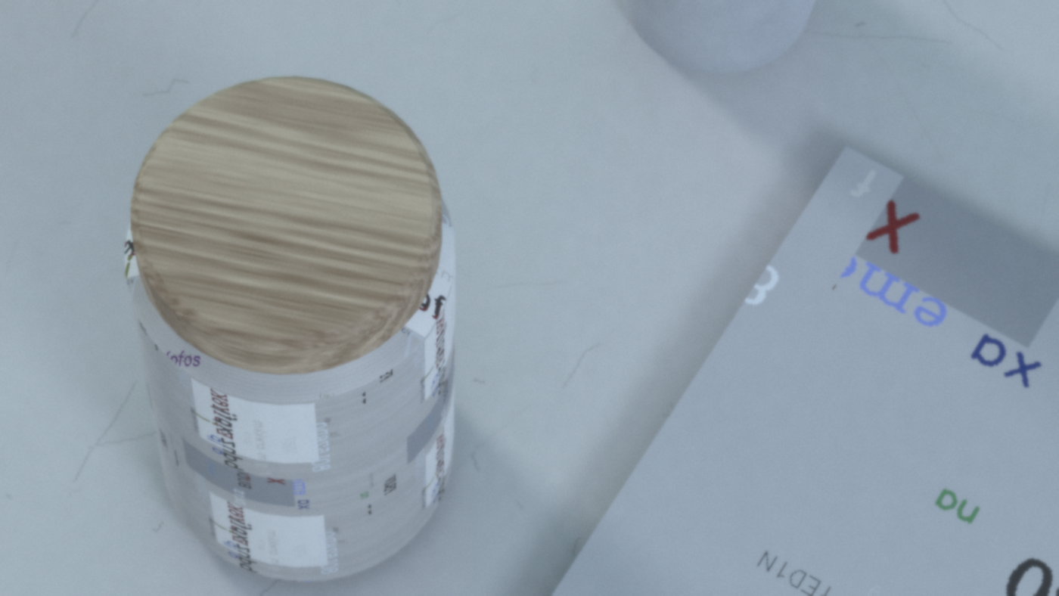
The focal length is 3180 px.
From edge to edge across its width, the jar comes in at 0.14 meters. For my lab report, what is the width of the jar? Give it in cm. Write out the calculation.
True span = 14.0 cm (given)
No estimate is needed, so the answer is 14.0 cm.
